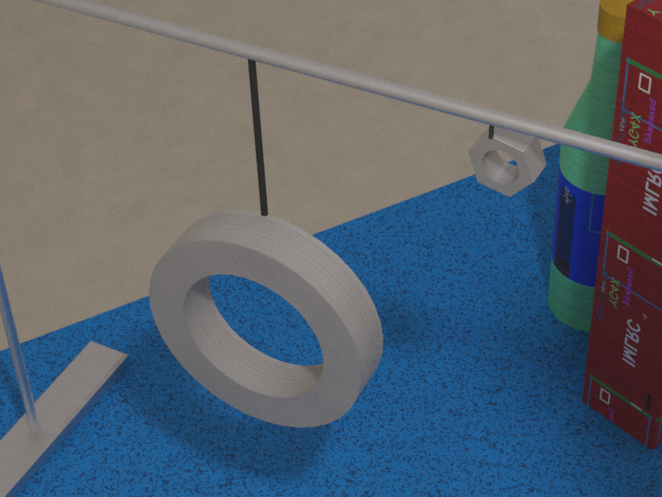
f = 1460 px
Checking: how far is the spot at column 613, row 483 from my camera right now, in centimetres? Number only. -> 86.2
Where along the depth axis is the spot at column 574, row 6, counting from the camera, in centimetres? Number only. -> 287.4
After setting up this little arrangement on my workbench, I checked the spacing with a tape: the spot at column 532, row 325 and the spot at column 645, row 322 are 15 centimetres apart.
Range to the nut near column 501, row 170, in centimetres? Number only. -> 62.1
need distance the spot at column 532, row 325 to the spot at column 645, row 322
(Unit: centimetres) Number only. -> 15
